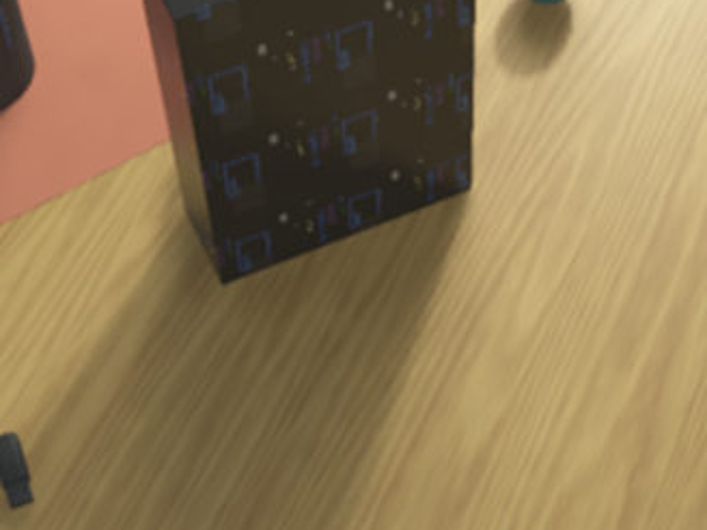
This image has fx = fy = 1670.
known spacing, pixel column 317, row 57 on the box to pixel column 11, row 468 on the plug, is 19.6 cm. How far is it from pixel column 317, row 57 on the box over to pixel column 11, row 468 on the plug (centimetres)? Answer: It comes to 19.6 cm.
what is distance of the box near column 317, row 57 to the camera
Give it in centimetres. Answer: Depth: 61.3 cm.
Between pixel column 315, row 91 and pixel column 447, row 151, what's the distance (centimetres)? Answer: It comes to 8.6 cm.
